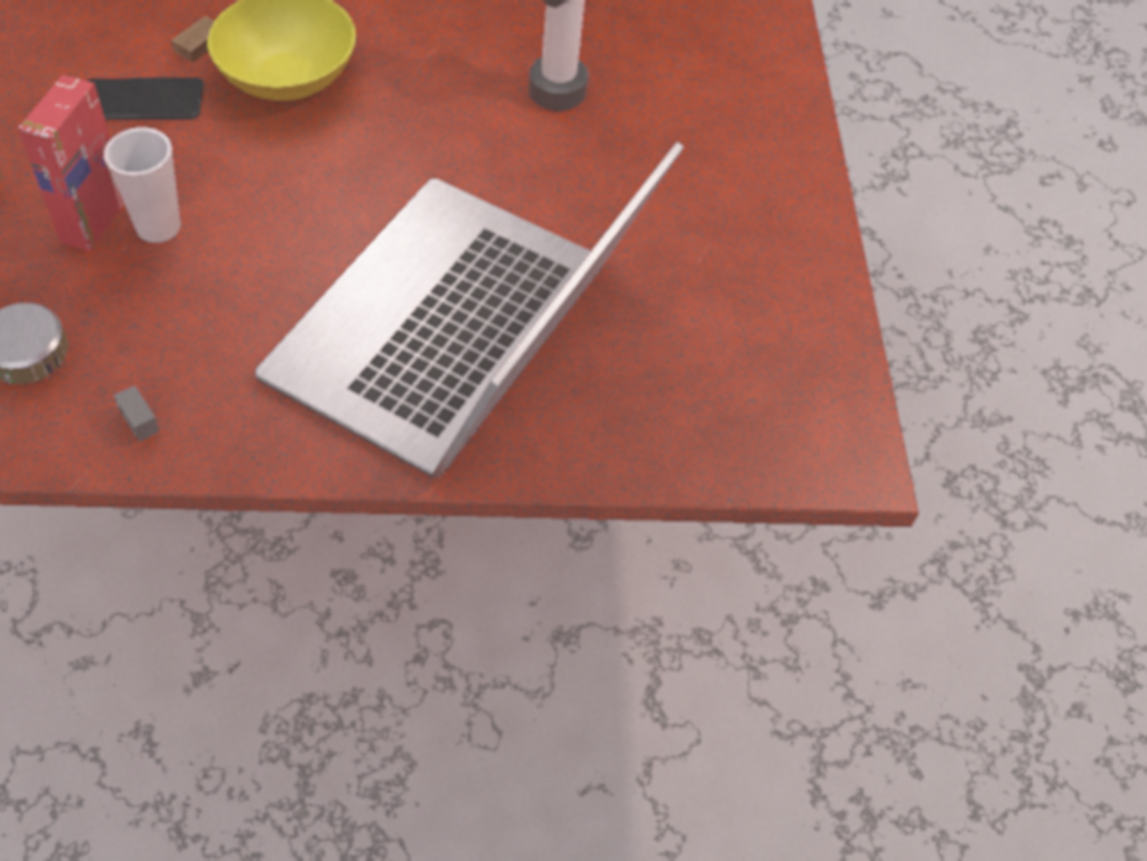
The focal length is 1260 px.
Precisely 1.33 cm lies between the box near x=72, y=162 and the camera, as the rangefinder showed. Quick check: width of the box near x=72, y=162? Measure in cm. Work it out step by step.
1.33 cm can't be right, so I'll go by the picture.
Distance ≈ 132.9 cm
Edges: (35, 175), (102, 155)
Span in the image = √((102 − 35)² + (175 − 155)²) = 70 px
True span = distance × span in the image ÷ focal length = 132.9 × 70 ÷ 1260 = 7.4 cm
